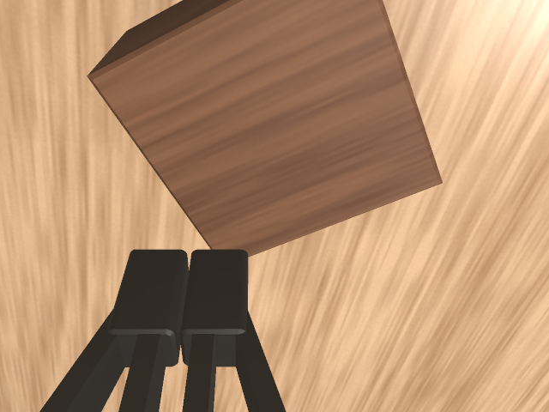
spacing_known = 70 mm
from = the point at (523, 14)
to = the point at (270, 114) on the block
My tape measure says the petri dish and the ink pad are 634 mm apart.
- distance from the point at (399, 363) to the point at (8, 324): 147 mm.
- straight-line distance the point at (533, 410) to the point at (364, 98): 184 mm.
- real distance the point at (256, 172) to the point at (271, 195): 7 mm.
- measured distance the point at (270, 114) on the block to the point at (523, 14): 70 mm.
